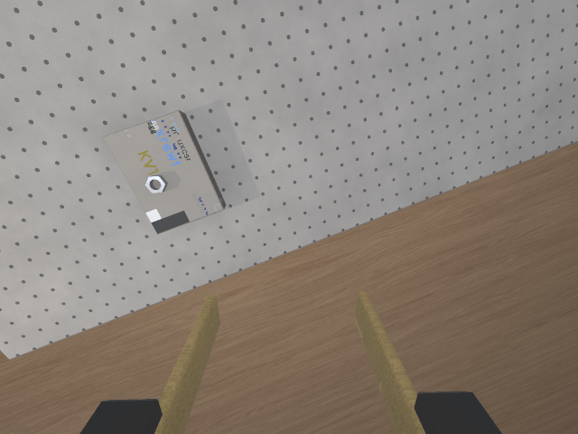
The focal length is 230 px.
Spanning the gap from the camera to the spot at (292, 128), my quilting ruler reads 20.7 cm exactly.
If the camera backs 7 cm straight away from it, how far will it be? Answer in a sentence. That would be 27.7 cm.
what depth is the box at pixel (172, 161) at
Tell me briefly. 18.1 cm.
